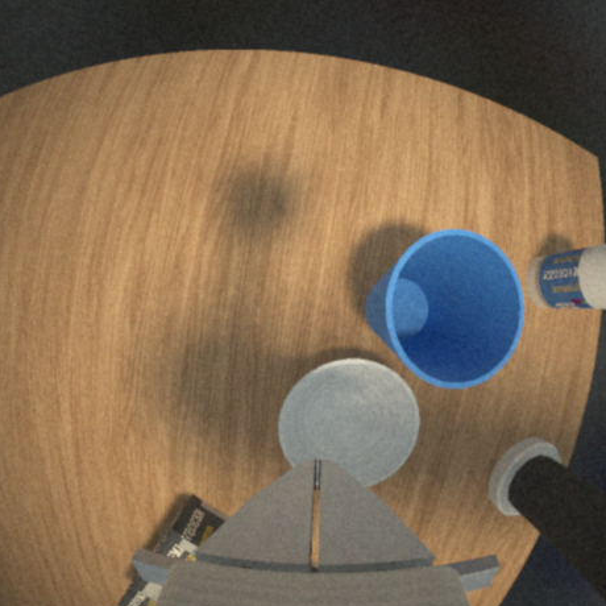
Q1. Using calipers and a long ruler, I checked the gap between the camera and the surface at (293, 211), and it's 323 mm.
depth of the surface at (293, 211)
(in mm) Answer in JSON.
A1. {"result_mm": 323}

